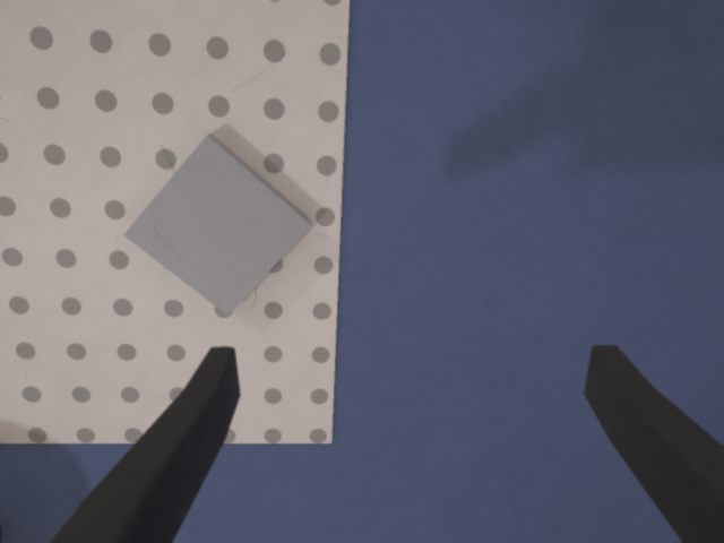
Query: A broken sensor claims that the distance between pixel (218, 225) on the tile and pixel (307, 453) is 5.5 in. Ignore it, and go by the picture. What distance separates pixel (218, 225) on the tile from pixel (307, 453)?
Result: Straight line: 4.9 in.
